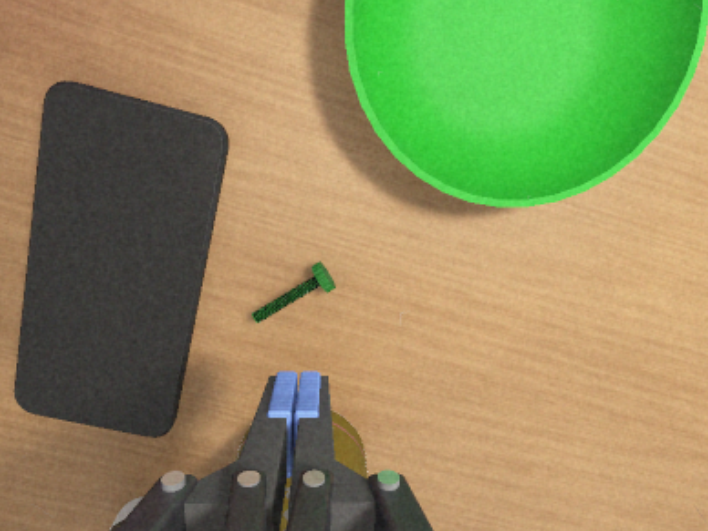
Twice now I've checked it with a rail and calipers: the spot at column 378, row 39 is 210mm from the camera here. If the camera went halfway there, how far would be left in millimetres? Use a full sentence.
That comes to 105mm.
